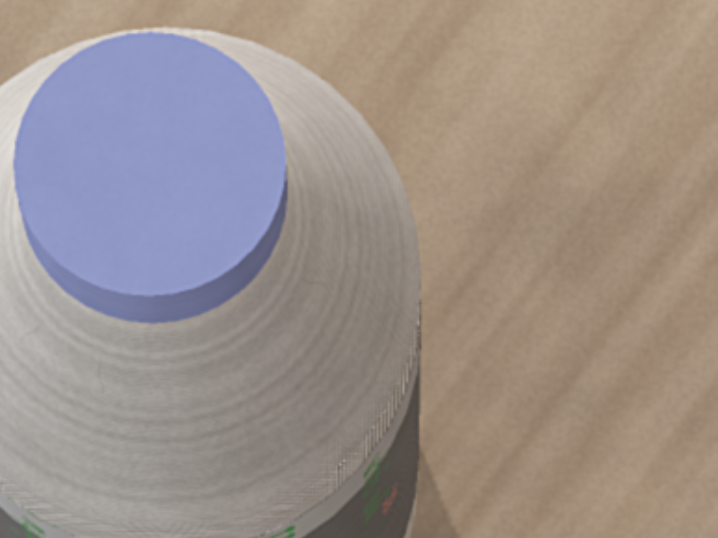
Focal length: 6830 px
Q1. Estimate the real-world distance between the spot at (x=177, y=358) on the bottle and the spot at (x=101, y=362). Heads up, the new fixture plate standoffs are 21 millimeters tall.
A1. Straight line: 9 millimeters.

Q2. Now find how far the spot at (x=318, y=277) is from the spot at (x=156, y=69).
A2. roughly 38 millimeters

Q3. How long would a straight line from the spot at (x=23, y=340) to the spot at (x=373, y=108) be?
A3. My estimate is 155 millimeters.

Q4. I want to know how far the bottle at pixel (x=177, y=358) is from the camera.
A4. Around 770 millimeters.

